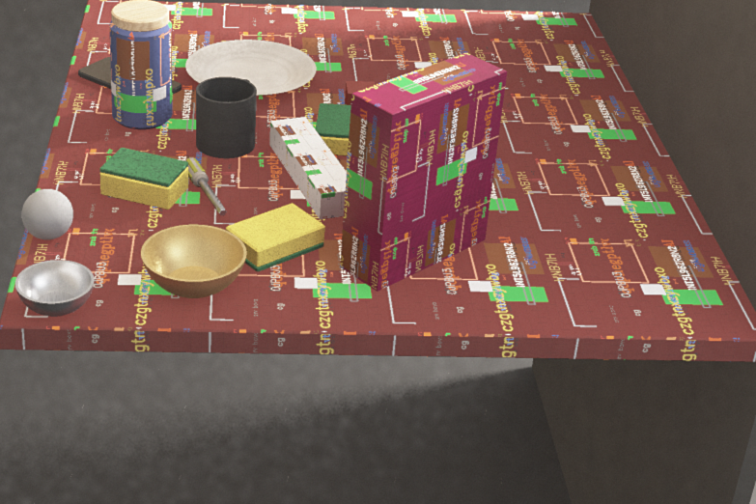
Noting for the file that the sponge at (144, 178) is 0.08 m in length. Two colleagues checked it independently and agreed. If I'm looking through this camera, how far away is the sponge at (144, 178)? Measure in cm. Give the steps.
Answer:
Real size = 8.0 cm, as given
Edge pixels: (99, 168), (187, 187)
Apparent size = √((187 - 99)² + (187 - 168)²) = 90 px
Focal length ≈ 1360 px
Depth = focal length × real size / apparent size = 1360 × 8.0 / 90 = 120.9 cm
